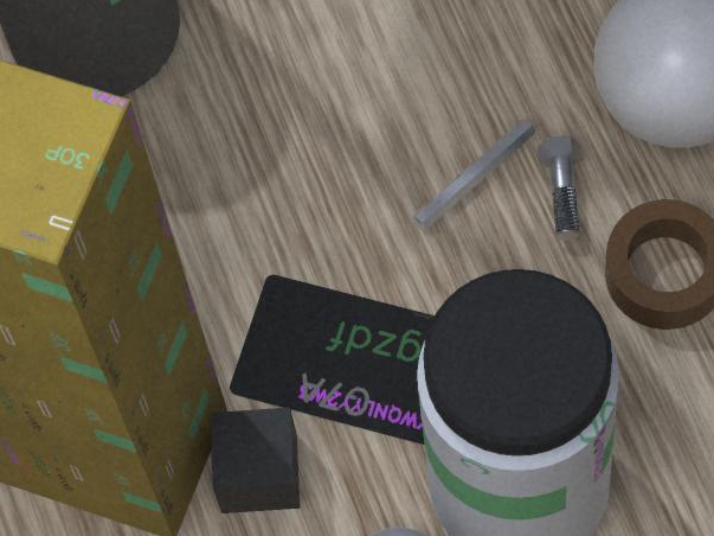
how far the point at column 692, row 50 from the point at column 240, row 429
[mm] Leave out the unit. 231
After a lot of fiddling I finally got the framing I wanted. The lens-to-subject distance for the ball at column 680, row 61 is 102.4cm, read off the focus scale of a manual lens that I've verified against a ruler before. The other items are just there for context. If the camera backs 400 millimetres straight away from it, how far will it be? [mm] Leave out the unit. 1424
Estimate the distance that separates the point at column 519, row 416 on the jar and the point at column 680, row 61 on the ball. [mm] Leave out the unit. 202
